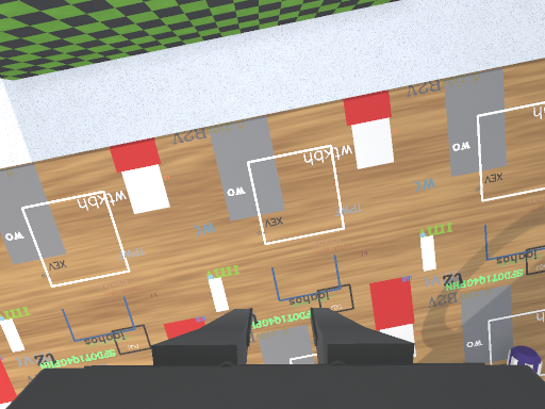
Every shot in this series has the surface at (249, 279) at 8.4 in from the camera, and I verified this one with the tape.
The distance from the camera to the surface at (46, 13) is 20.9 in.
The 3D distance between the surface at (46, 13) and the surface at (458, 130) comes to 24.1 in.
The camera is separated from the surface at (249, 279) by 8.4 in.
